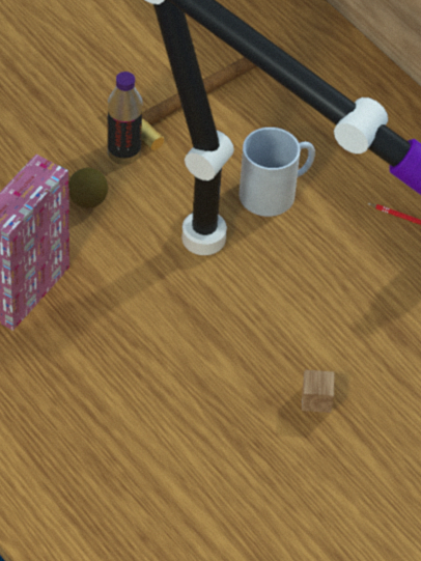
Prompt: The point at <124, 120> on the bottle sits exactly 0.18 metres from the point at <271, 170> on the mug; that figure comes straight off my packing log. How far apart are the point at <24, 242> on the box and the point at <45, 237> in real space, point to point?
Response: 0.05 metres

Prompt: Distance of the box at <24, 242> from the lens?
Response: 2.22 metres

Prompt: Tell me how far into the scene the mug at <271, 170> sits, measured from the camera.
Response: 2.37 metres

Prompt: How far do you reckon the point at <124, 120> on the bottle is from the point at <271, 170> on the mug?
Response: 0.18 metres

